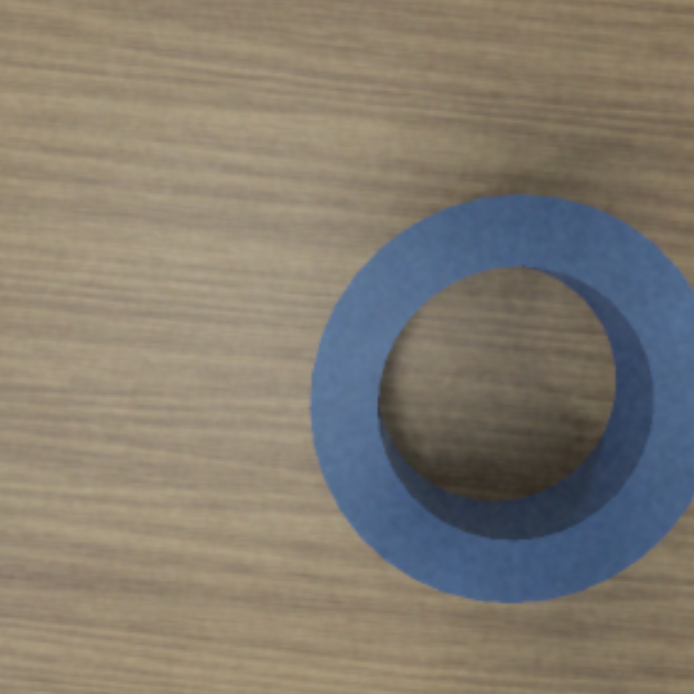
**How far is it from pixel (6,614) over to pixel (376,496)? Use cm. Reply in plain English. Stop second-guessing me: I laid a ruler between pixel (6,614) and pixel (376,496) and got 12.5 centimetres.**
12.5 centimetres, going by the figure you gave.

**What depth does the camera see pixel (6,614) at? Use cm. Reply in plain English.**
The depth is 30.6 centimetres.

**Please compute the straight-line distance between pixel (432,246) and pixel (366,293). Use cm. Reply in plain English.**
It comes to 1.9 centimetres.

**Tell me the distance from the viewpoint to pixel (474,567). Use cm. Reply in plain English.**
That's 25.8 centimetres.

